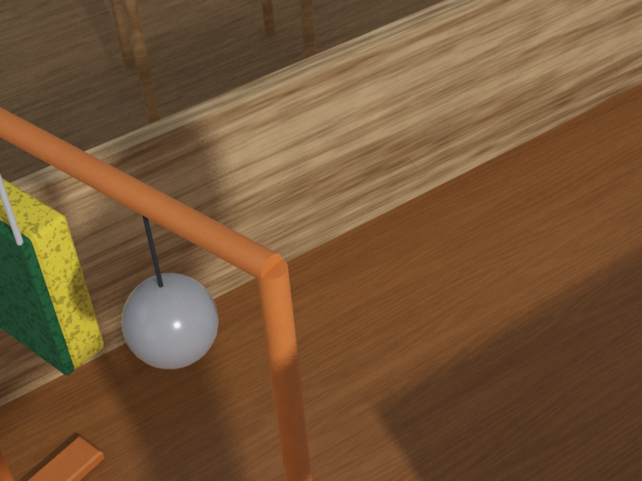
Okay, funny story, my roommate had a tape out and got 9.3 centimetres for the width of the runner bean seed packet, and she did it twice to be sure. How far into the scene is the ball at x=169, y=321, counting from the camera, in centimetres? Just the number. 44.8
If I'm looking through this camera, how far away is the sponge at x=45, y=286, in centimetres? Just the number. 55.4
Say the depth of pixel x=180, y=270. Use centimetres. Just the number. 99.6
